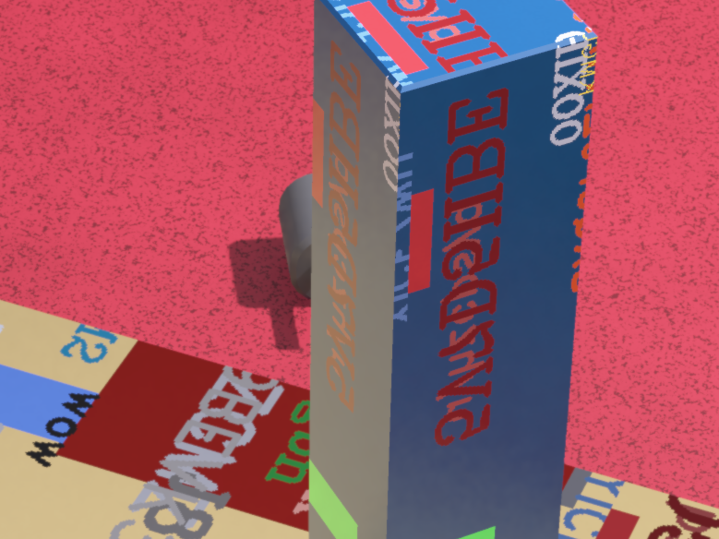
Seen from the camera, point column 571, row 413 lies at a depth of 829 millimeters.
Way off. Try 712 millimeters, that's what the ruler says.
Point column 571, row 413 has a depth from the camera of 712 millimeters.
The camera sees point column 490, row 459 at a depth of 571 millimeters.
